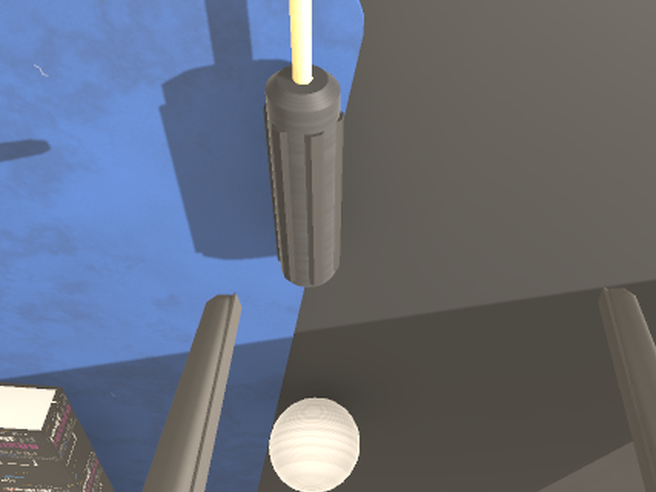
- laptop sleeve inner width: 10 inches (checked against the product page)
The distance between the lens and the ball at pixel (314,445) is 11.1 inches.
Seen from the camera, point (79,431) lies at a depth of 13.7 inches.
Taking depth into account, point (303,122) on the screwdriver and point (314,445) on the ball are 6.9 inches apart.
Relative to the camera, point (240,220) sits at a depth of 8.3 inches.
